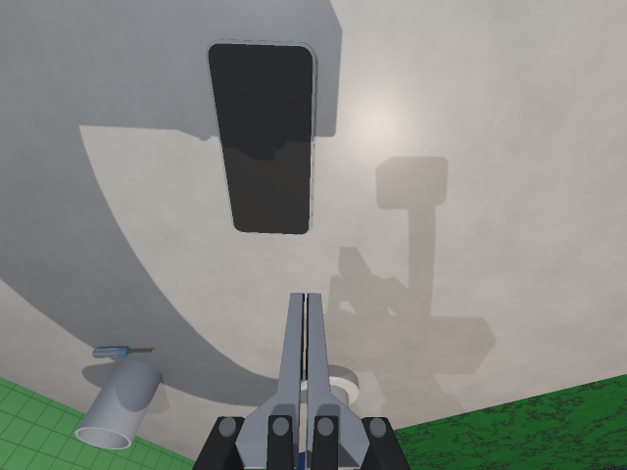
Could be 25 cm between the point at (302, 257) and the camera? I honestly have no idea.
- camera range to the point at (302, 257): 30 cm.
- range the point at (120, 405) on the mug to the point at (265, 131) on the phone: 39 cm.
